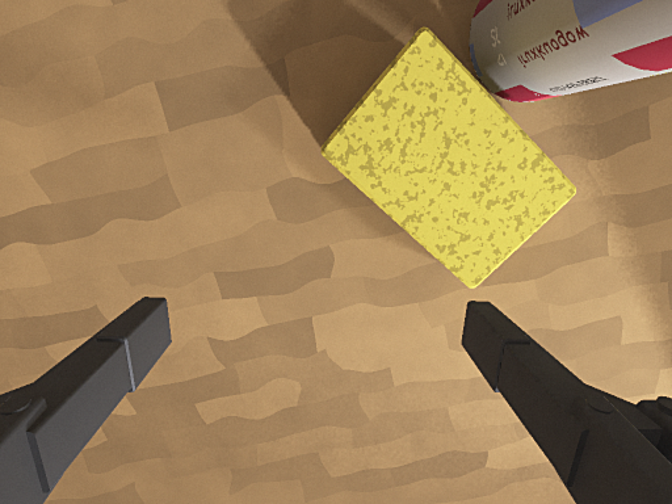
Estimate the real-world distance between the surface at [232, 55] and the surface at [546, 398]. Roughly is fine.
0.21 m

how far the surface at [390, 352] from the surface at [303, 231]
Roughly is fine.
0.1 m

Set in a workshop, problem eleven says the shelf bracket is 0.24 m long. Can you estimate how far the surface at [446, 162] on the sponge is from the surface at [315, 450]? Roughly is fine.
0.23 m

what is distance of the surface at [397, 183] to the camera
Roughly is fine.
0.17 m

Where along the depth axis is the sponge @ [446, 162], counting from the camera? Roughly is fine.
0.17 m

